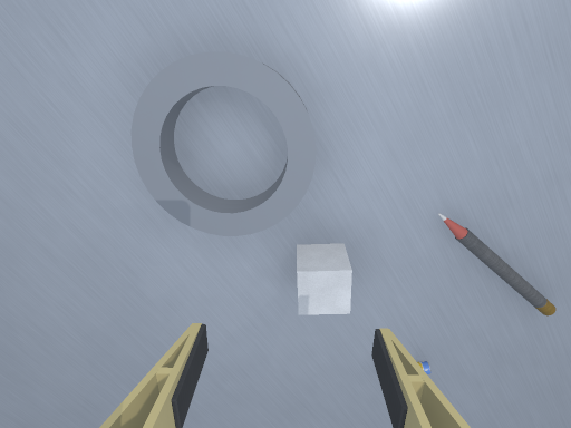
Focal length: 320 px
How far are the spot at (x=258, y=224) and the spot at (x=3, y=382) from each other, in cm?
31.7 cm.
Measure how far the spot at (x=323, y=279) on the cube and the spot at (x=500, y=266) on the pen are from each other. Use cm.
13.2 cm.
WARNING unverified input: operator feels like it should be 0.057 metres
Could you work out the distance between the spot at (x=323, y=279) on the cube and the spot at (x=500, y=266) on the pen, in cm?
13.2 cm.
